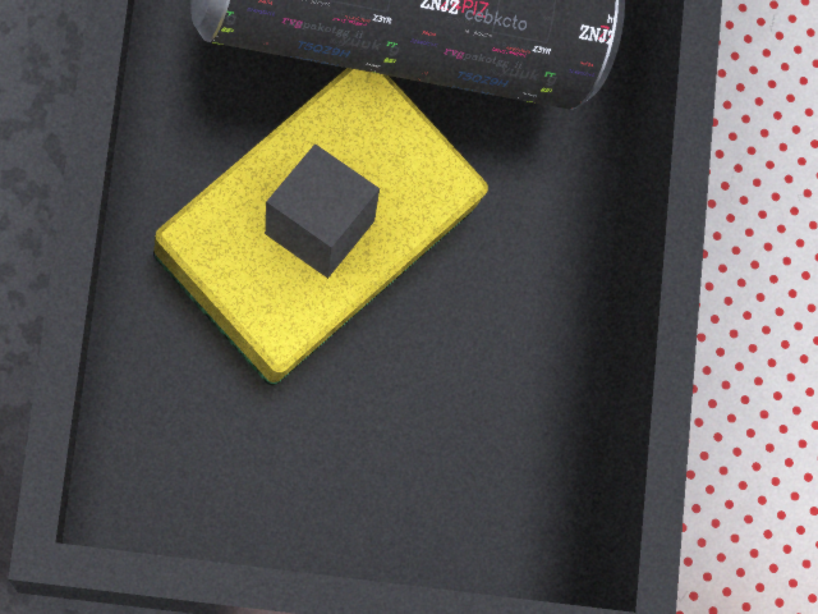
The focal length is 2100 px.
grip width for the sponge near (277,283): 0.06 m
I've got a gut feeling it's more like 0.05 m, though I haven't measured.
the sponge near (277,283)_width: 0.06 m
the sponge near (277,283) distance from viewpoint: 0.68 m
